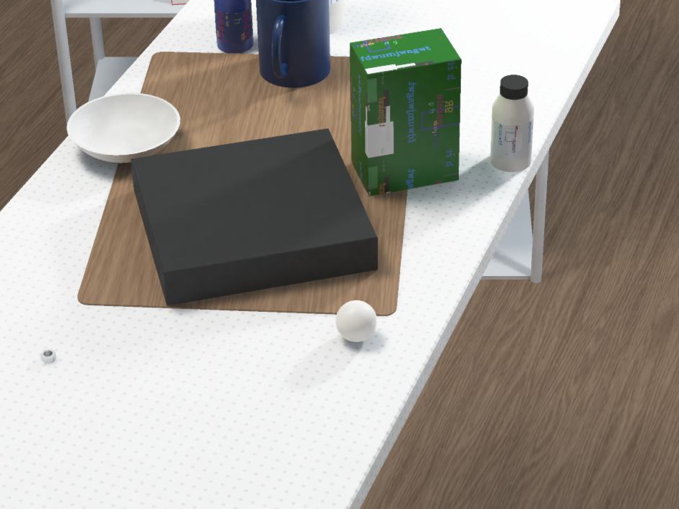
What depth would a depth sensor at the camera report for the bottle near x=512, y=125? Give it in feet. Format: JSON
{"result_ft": 6.5}

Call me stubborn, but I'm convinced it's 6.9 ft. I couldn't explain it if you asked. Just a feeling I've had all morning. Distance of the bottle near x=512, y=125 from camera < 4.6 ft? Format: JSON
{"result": false}

